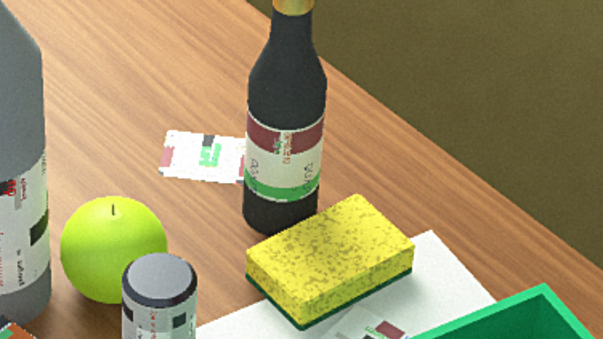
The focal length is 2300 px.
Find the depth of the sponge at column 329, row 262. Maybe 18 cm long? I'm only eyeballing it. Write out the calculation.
Physical size ~ 11.7 cm
Opposite edges: (265, 295), (395, 227)
Size in pixels = sqrt((395 - 265)**2 + (295 - 227)**2) = 147 px
Depth = focal length * physical size / size in pixels = 2300 * 11.7 / 147 = 183.1 cm
